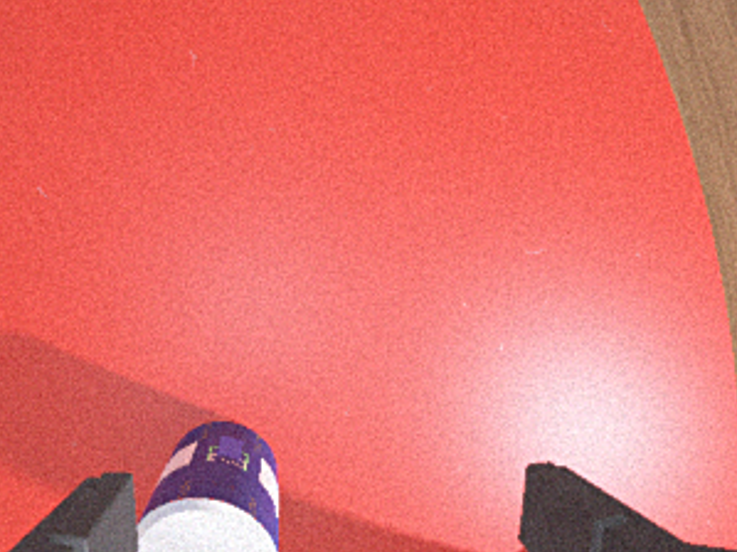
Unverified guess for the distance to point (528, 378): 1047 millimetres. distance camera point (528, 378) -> Roughly 367 millimetres.
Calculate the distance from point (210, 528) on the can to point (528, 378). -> Roughly 227 millimetres.
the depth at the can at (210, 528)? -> Roughly 219 millimetres.
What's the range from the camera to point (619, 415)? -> Roughly 381 millimetres.
